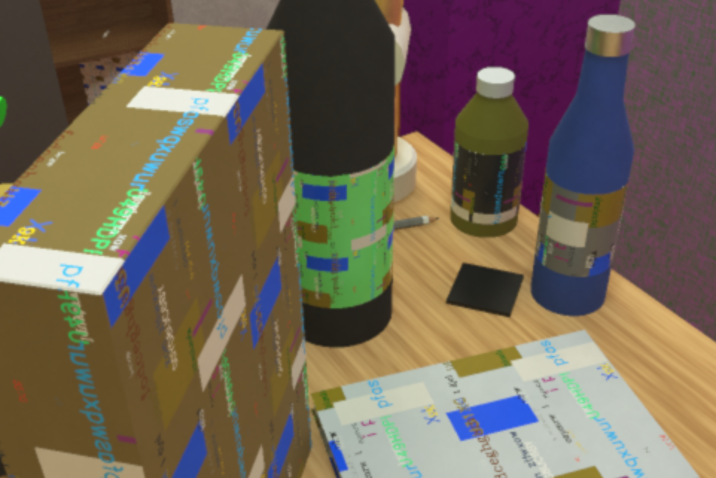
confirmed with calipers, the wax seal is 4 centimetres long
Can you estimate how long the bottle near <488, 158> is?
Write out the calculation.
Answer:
Depth ≈ 76.4 cm
Edge pixels: (482, 237), (496, 68)
Span in the image = √((496 − 482)² + (237 − 68)²) = 170 px
Focal length ≈ 900 px
Real span = depth × span in the image / focal length = 76.4 × 170 / 900 = 14.4 cm
